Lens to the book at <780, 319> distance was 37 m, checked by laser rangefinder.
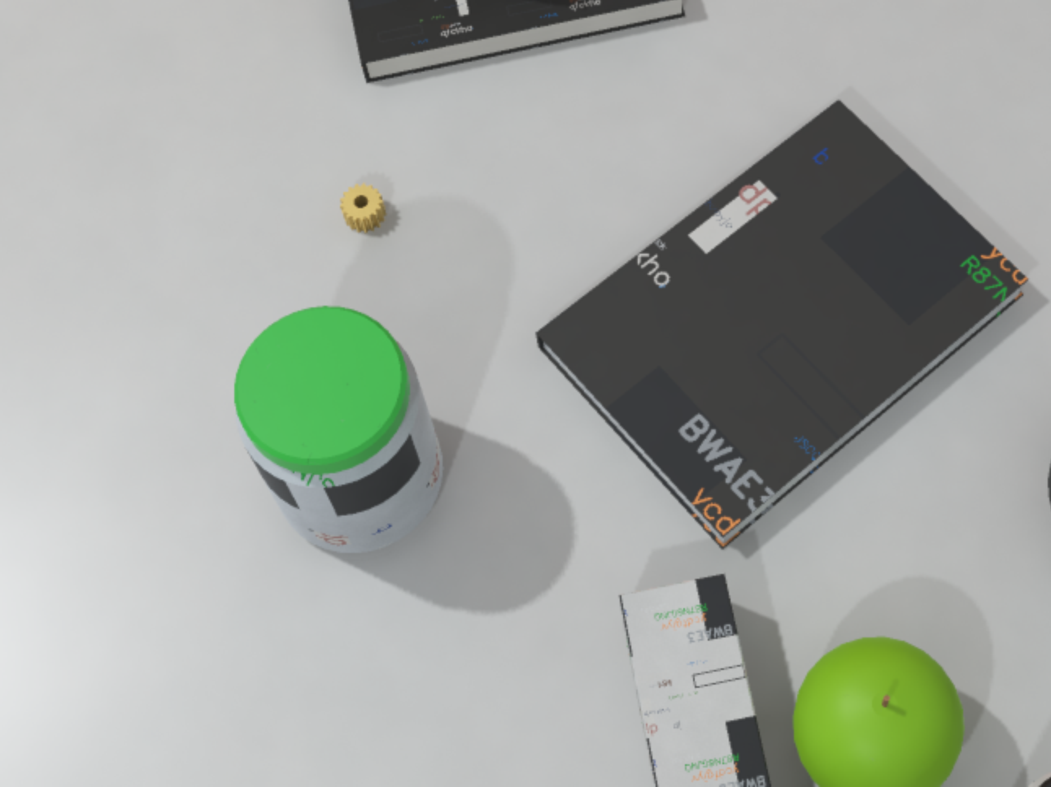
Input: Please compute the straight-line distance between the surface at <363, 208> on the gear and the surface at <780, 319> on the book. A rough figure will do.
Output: Estimated: 8in.
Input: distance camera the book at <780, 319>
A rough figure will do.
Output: That 37 m doesn't fit this picture. I'd estimate 37in.
